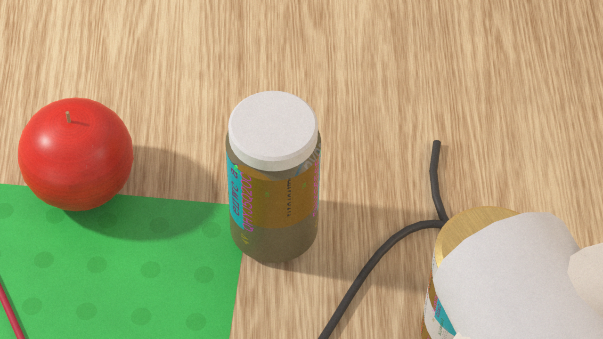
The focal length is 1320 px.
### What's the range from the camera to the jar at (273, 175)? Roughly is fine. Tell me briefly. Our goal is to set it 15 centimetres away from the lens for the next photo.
The camera sees the jar at (273, 175) at a depth of 86 centimetres.

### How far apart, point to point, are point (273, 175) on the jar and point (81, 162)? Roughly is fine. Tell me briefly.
Going straight from point (273, 175) on the jar to point (81, 162) covers 15 centimetres.

